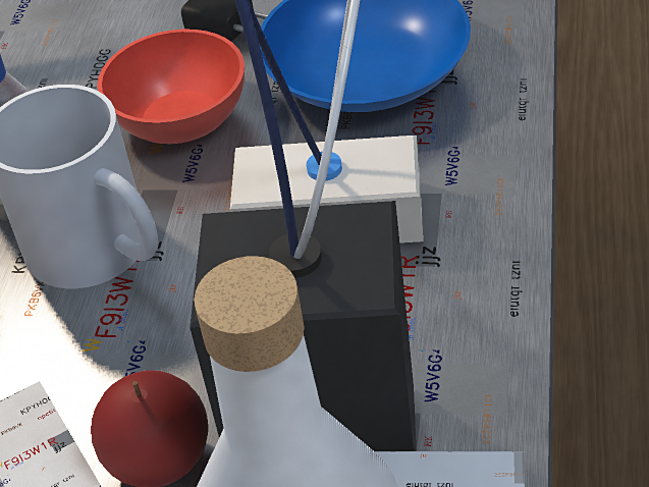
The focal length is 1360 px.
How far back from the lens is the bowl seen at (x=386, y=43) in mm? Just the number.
955
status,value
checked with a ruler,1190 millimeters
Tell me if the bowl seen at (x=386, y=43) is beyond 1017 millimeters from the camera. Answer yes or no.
yes
